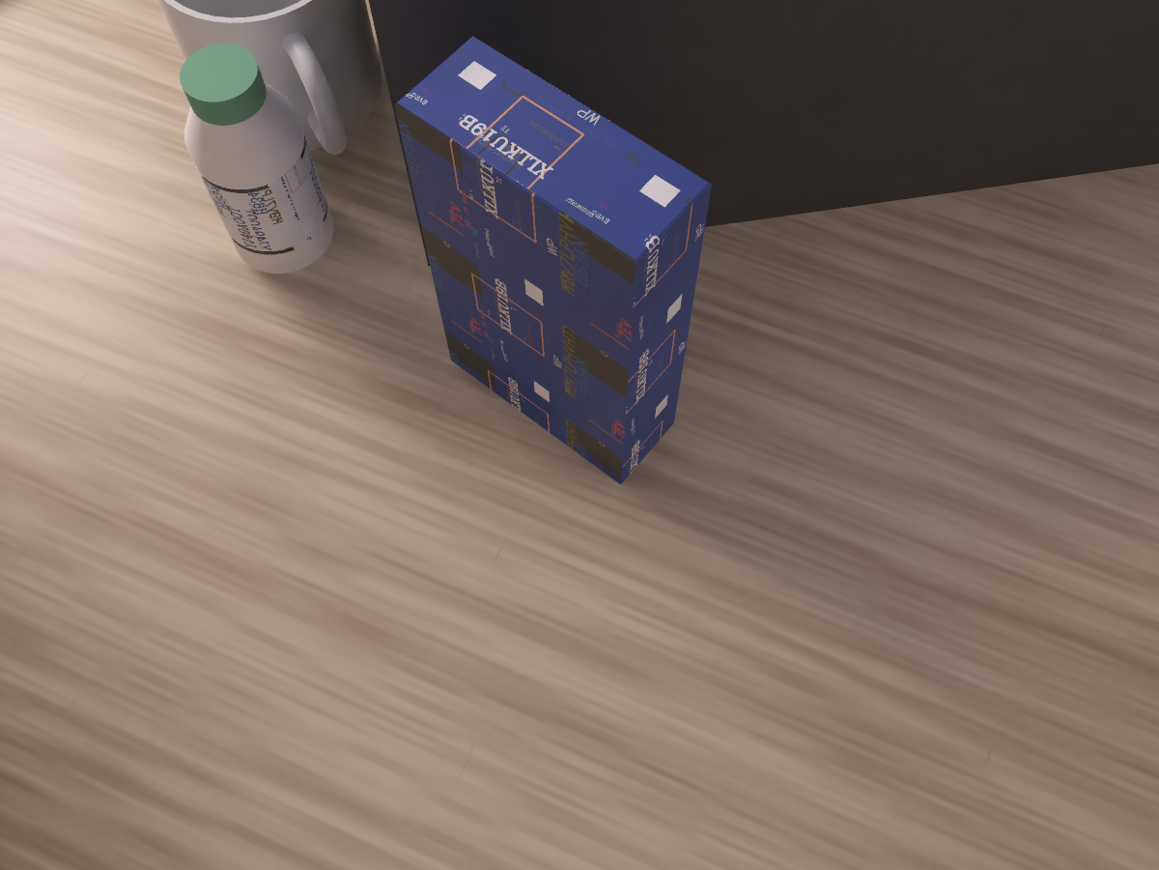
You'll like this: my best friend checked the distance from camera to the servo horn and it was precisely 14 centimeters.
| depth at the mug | 47 centimeters |
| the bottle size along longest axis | 11 centimeters |
